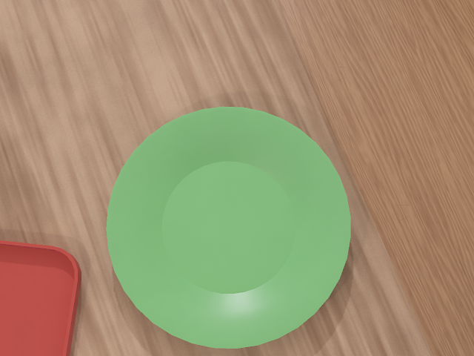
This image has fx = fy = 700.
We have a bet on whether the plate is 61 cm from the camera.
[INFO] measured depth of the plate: 48 cm
